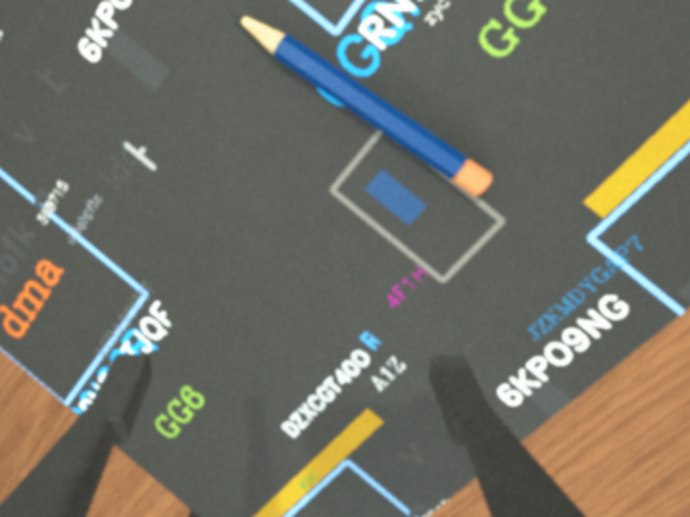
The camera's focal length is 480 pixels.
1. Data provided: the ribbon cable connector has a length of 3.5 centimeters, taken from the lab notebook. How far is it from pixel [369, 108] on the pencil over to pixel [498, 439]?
12.7 centimeters
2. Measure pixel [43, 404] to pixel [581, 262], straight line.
130.4 centimeters
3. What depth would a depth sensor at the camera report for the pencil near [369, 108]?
18.3 centimeters
